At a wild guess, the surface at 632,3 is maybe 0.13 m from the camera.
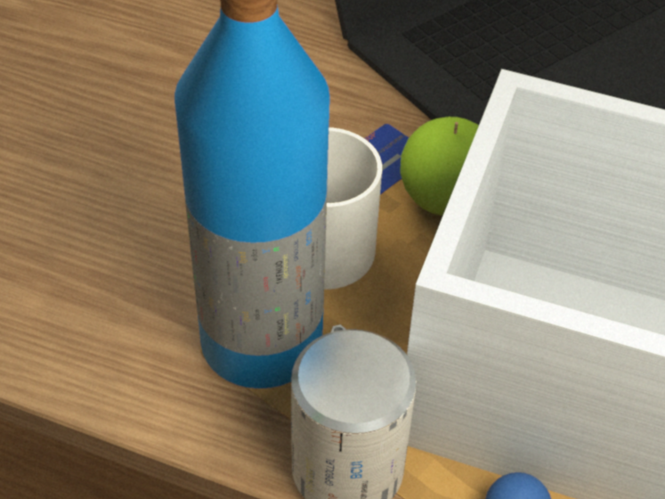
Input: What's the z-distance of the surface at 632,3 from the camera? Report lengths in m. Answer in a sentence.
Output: I'd say 1.073 m.
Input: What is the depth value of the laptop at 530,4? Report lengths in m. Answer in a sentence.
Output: It's roughly 1.068 m from the lens.
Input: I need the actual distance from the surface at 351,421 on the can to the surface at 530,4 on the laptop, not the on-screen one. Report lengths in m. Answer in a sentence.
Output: The distance is about 0.563 m.
